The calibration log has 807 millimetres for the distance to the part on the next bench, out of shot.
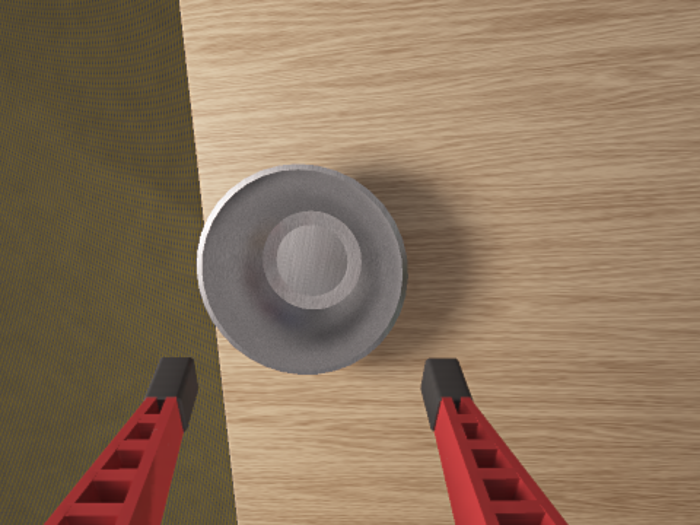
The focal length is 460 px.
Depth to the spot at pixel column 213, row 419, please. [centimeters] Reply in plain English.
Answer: About 135.7 centimetres from the camera.
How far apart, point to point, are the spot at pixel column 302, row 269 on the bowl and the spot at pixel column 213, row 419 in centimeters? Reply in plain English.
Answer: Straight line: 121.3 centimetres.
